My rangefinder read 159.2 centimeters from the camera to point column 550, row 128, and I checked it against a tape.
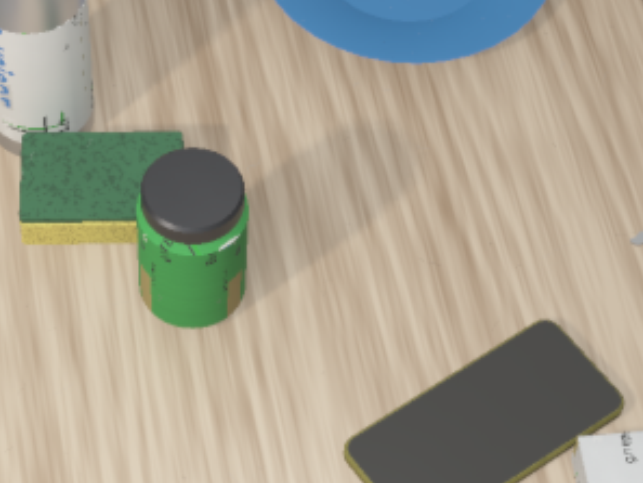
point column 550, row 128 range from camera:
159.2 centimeters
